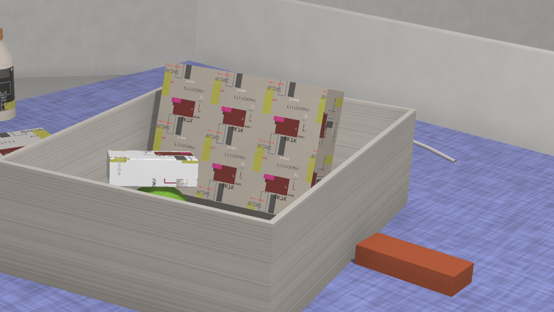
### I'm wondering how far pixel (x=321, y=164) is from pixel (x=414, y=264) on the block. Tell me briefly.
Straight-line distance, pixel (x=414, y=264) on the block to pixel (x=321, y=164): 17.6 centimetres.

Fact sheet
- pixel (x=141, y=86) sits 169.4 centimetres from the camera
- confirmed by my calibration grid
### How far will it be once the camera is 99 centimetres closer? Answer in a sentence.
Going by the figure you gave, it's 70.4 centimetres.

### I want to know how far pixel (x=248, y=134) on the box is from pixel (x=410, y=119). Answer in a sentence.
Between pixel (x=248, y=134) on the box and pixel (x=410, y=119), the distance is 19.4 centimetres.

